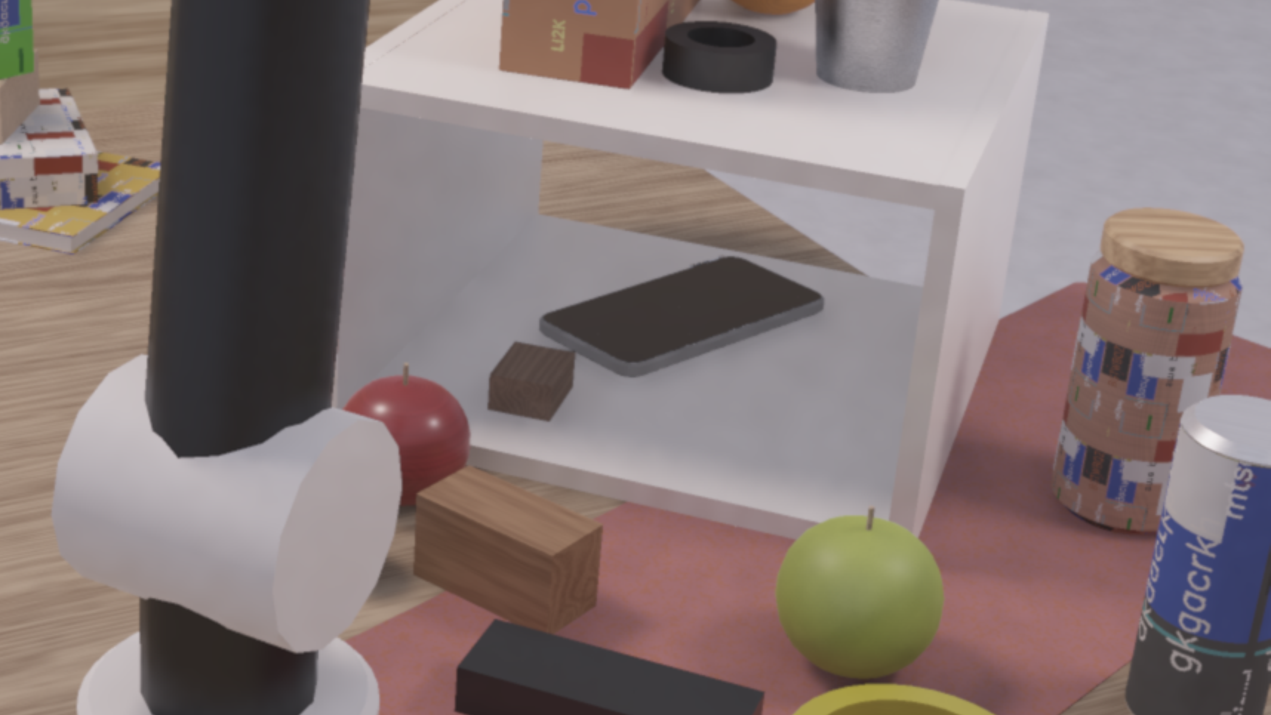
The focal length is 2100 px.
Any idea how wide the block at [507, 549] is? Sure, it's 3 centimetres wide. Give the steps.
True size ~ 3.0 cm (given)
No estimate is needed, so the answer is 3.0 cm.
